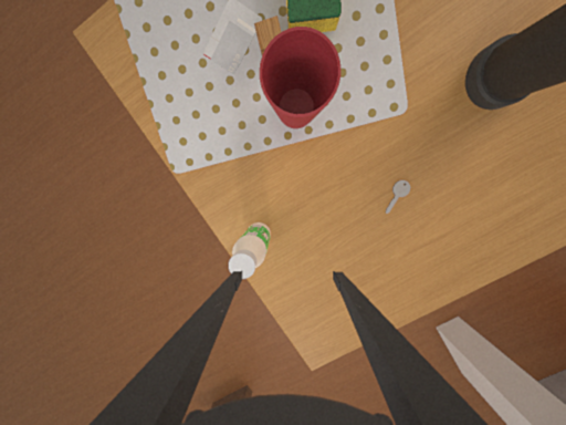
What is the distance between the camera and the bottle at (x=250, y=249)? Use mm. About 235 mm from the camera.
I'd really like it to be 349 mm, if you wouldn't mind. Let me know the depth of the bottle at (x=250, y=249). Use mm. Its depth is about 235 mm.
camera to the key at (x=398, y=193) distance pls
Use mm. Around 318 mm.
